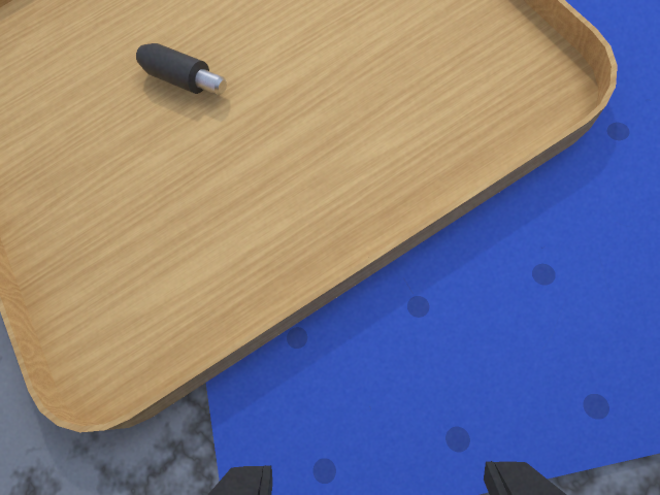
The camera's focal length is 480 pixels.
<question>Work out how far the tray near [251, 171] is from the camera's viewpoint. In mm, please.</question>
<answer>219</answer>
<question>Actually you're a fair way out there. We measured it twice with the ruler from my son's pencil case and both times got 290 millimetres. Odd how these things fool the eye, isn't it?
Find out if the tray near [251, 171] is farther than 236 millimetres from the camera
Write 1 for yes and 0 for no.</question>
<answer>1</answer>
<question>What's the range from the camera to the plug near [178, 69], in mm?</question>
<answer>297</answer>
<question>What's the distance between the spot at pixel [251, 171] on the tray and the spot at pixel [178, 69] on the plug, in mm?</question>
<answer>80</answer>
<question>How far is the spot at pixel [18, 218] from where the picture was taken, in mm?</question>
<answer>304</answer>
